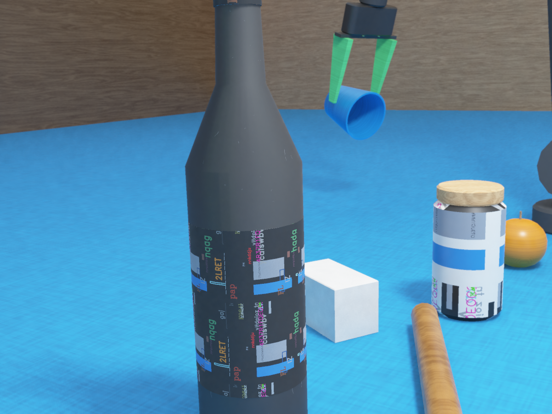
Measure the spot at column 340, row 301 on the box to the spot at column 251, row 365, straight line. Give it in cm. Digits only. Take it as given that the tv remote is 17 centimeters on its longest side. 19
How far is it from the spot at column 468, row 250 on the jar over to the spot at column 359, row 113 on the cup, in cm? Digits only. 61
